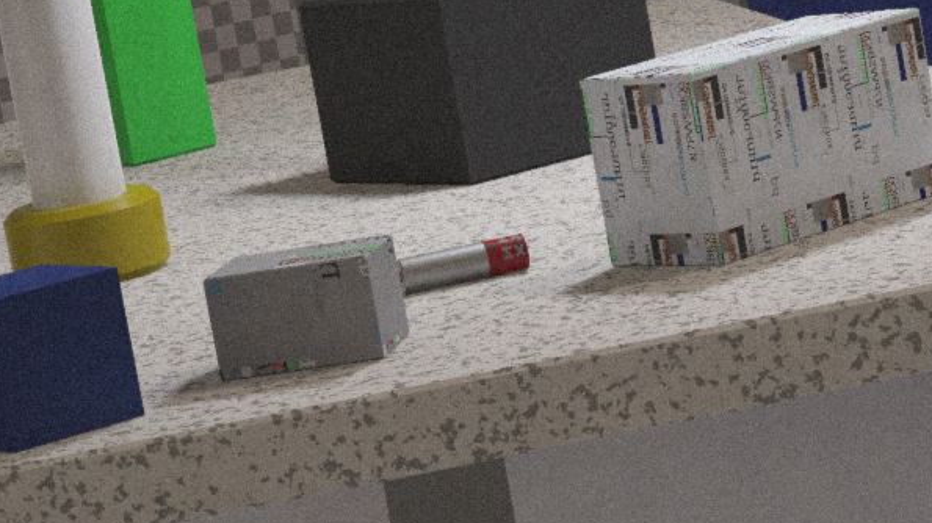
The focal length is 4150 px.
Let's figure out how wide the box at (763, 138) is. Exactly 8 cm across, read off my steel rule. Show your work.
True size ≈ 8.0 cm (your figure)
Answer: 8.0 cm
